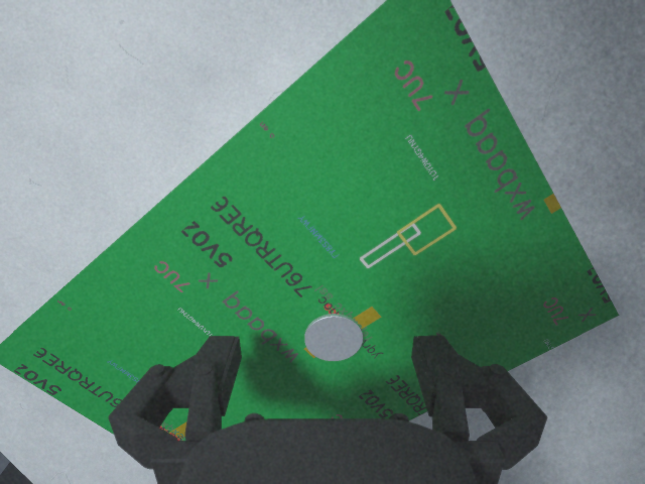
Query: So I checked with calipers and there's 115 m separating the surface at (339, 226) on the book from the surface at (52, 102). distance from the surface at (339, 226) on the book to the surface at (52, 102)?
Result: I think there's been a mix-up: it looks like 115mm, not 115 m.
